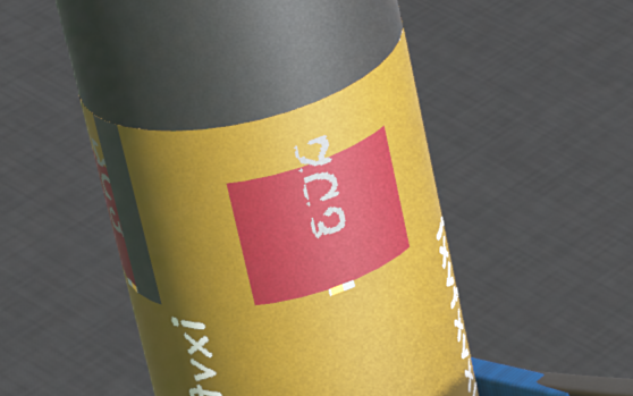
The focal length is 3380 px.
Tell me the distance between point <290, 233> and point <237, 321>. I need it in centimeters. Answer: 2.6 centimetres
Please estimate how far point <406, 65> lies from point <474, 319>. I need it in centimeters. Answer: 72.7 centimetres
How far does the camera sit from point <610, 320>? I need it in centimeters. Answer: 150 centimetres
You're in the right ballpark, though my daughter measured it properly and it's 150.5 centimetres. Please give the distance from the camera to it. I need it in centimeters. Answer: 150.5 centimetres
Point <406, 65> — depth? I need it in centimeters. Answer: 77.4 centimetres
